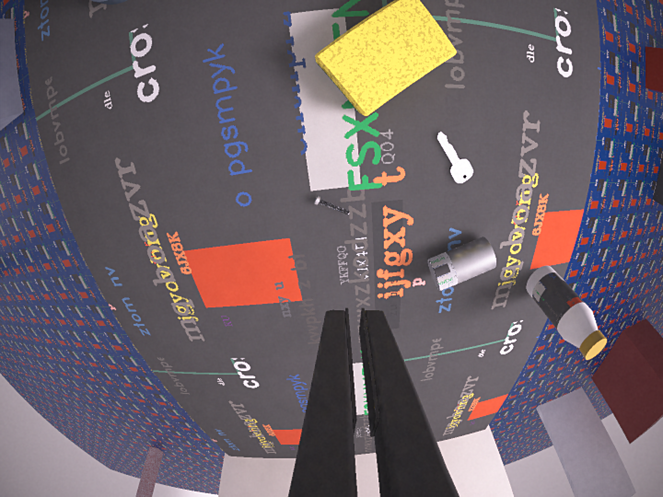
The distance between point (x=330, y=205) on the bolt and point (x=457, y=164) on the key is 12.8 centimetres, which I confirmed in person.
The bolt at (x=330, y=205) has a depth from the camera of 27.3 centimetres.
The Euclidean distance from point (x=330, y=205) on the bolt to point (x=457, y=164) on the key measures 12.8 centimetres.
